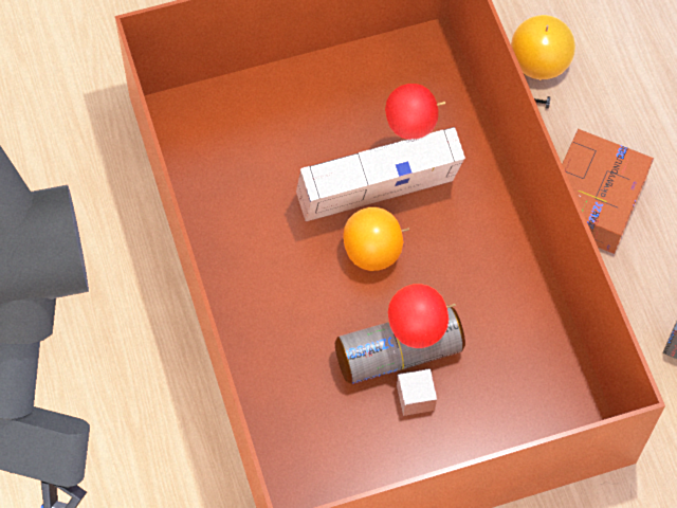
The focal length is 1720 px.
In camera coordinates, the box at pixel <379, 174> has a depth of 6.2 feet.
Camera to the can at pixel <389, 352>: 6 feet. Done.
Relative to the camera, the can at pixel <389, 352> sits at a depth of 6 feet.
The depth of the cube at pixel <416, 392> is 6 feet.
